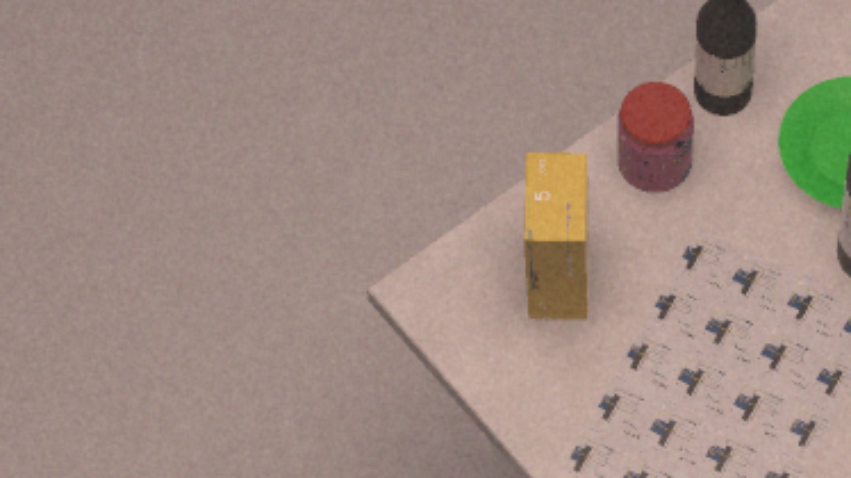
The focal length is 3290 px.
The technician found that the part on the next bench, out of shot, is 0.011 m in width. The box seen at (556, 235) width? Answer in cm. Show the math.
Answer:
Distance from the camera ≈ 311.5 cm
Opposite edges: (524, 235), (588, 235)
Span in pixels = 588 − 524 = 64 px
Actual span = distance from the camera × span in pixels / focal length = 311.5 × 64 / 3290 = 6.1 cm
